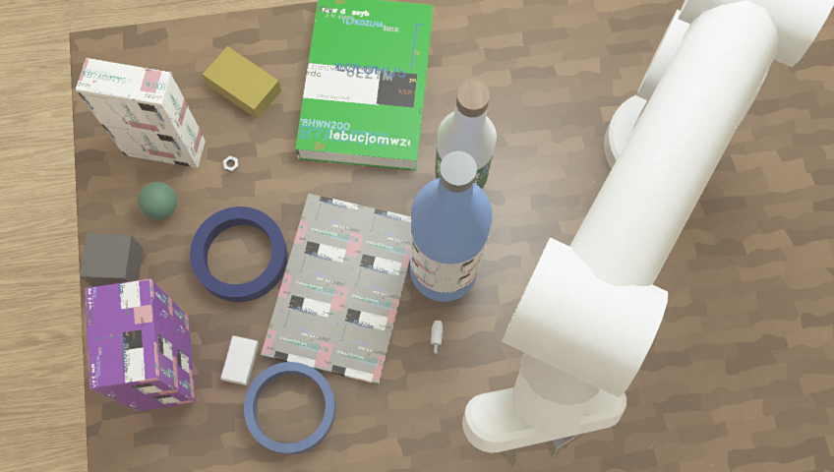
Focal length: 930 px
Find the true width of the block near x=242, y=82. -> about 2 inches
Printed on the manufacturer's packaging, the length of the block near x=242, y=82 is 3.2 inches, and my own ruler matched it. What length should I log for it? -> 3.2 inches
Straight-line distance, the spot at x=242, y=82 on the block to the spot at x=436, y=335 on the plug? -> about 14.4 inches
